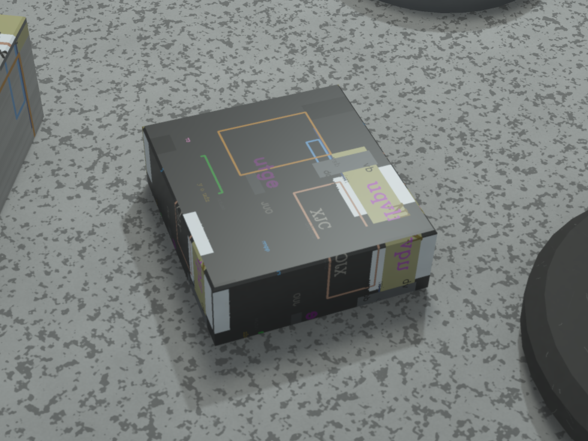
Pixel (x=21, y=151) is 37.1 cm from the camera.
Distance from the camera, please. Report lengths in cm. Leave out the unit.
37.1
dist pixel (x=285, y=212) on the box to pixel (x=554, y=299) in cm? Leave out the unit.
8.5
